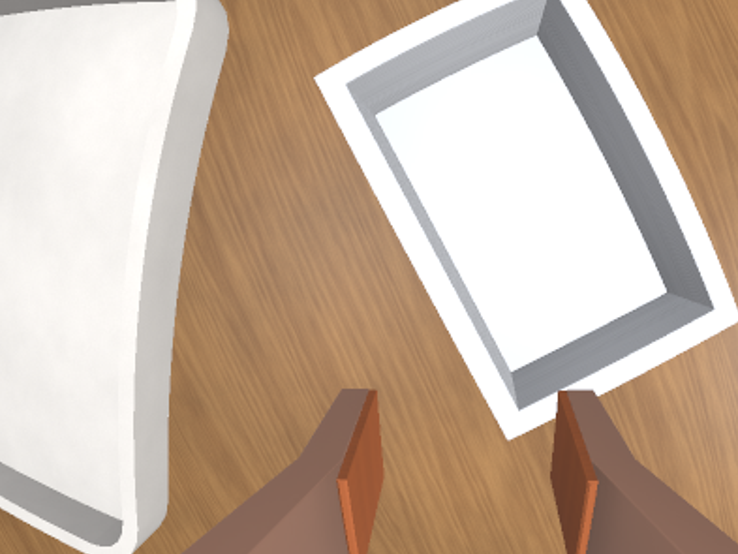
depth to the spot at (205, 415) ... 214 millimeters
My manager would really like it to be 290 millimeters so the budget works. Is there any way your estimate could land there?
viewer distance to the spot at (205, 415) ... 214 millimeters
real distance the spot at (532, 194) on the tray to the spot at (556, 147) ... 19 millimeters
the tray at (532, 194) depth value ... 177 millimeters
